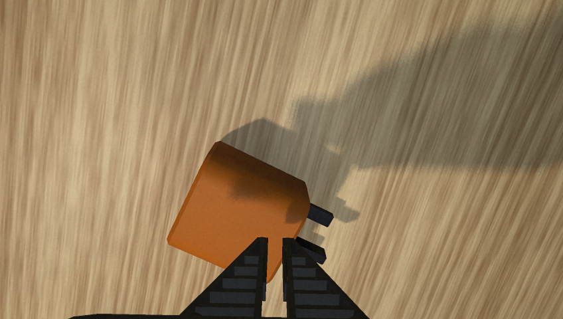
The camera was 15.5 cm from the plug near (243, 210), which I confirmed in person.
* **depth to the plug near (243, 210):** 15.5 cm
